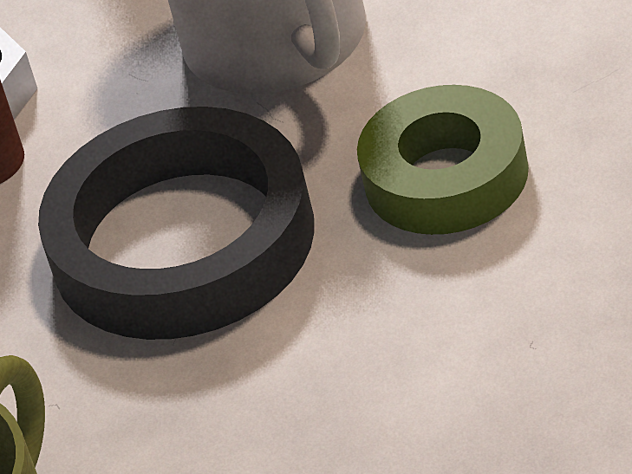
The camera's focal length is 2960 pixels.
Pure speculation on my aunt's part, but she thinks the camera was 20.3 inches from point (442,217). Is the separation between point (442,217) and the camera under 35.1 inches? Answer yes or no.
no
